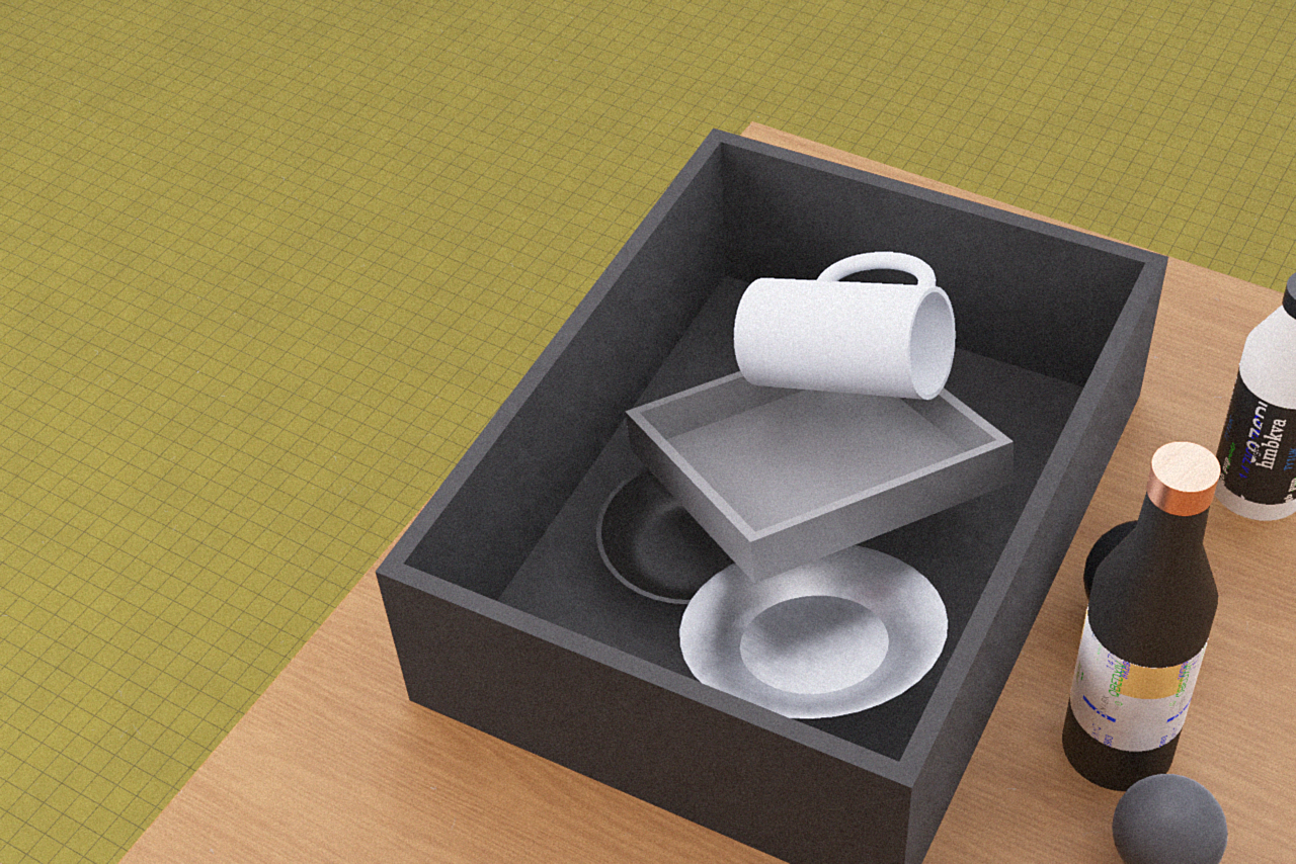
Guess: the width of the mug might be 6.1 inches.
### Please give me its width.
5.1 inches

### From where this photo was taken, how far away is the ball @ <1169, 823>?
36 inches

